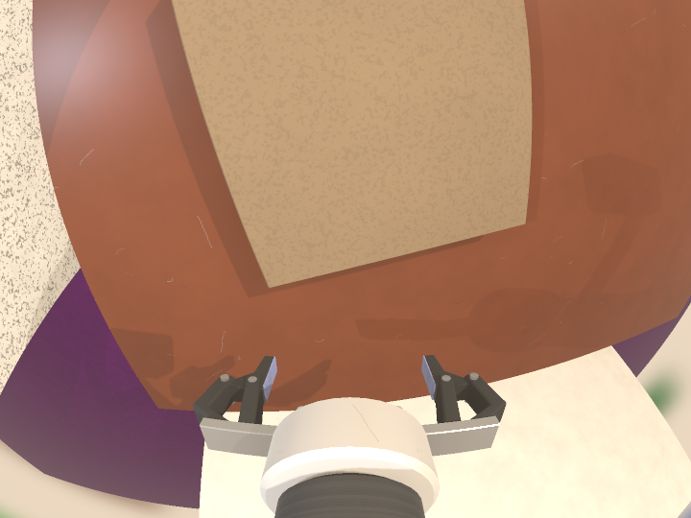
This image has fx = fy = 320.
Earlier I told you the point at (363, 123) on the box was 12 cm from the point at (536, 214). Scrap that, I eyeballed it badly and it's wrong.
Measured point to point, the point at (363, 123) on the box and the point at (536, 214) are 16.1 cm apart.
